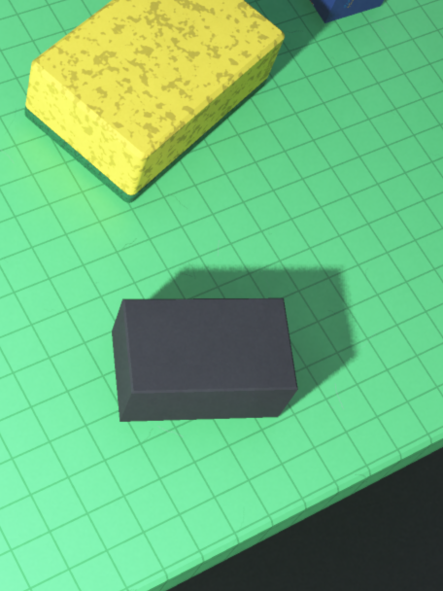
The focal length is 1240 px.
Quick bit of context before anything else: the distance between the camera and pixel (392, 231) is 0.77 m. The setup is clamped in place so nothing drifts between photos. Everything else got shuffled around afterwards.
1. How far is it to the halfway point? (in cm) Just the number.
38.5
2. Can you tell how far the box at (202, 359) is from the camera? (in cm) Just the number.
65.3
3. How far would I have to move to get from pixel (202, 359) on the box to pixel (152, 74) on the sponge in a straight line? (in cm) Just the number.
17.6
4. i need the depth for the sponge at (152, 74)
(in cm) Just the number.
71.9
